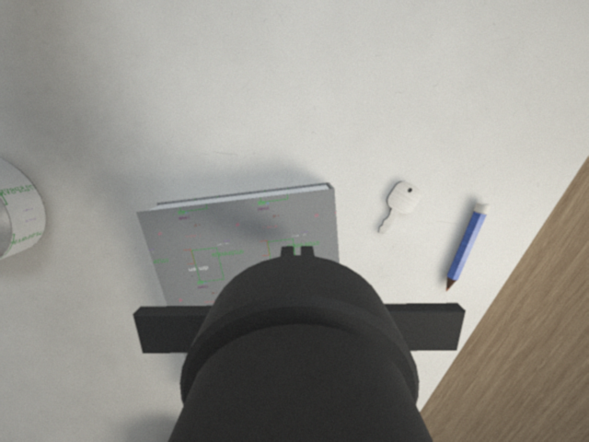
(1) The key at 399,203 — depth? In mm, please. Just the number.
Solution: 200
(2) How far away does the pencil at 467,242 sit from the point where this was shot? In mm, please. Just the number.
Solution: 207
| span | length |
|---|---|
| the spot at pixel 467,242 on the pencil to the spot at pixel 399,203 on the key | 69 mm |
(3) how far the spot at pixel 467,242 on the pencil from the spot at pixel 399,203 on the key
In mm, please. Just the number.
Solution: 69
